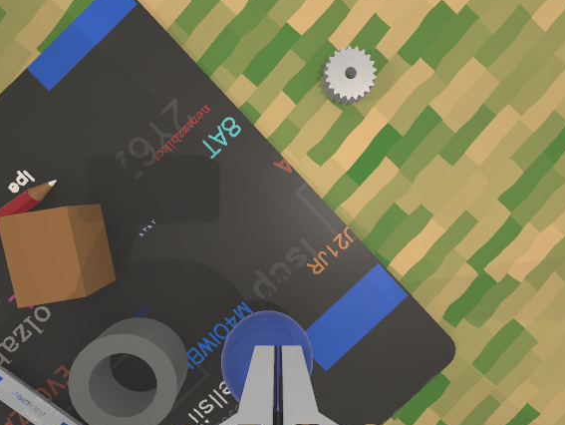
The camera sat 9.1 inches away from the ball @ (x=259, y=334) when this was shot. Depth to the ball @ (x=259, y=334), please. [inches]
9.1
